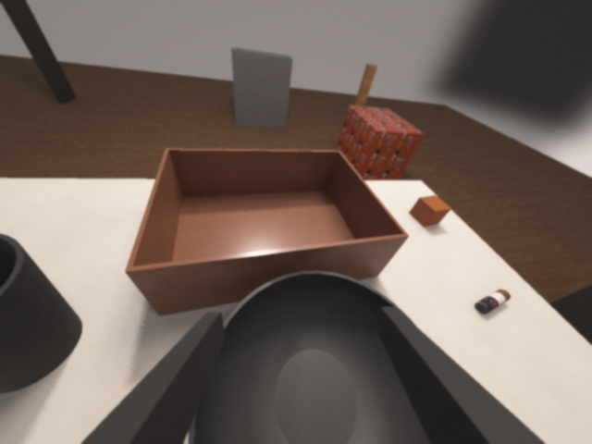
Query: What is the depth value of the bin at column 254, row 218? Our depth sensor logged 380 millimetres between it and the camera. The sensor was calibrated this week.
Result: 380 millimetres from the camera.
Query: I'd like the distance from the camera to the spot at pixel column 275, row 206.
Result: That's 411 millimetres.
